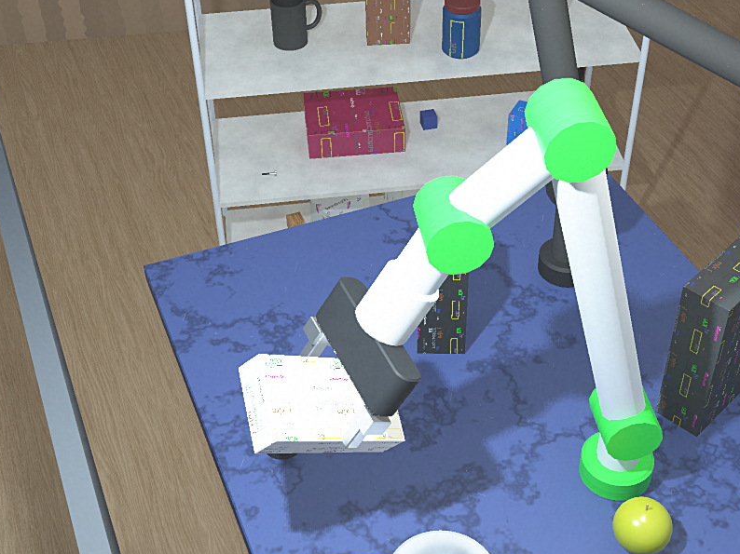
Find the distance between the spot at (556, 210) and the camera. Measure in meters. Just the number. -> 1.566
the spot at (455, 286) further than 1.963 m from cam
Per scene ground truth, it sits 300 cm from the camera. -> Yes.
